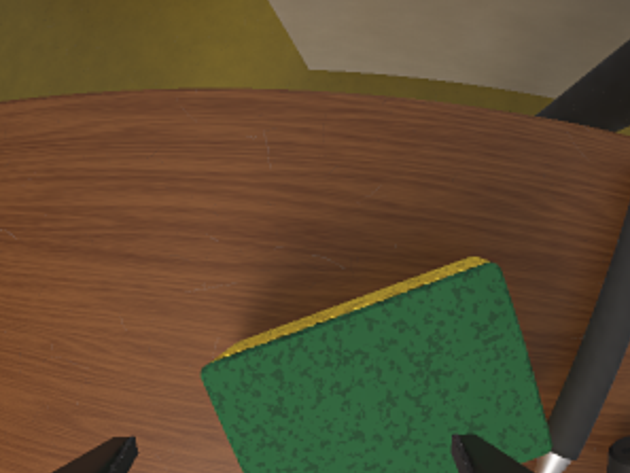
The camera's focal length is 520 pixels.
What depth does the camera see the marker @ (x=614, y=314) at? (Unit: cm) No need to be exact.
17 cm

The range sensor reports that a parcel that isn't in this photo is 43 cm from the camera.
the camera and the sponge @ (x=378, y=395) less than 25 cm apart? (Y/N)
Y

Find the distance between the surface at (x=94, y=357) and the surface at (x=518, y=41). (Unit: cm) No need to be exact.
82 cm

